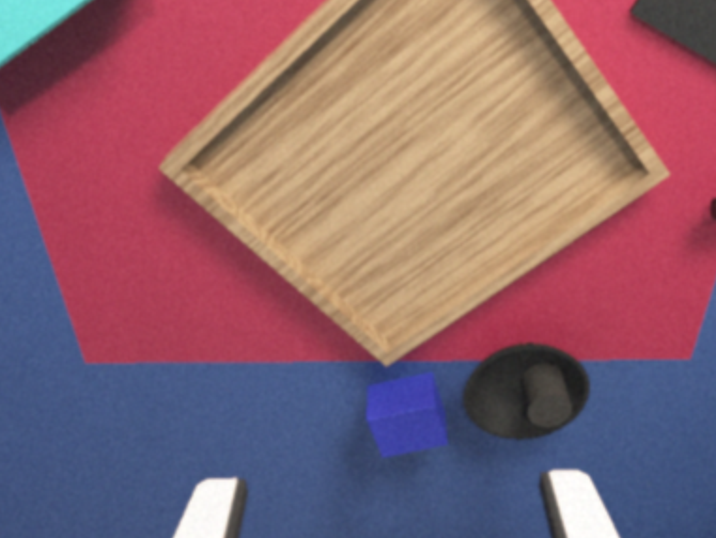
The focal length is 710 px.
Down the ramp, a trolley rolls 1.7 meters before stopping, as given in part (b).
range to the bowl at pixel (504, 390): 0.44 meters
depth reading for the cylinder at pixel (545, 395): 0.4 meters
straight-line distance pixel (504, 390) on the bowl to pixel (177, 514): 0.26 meters
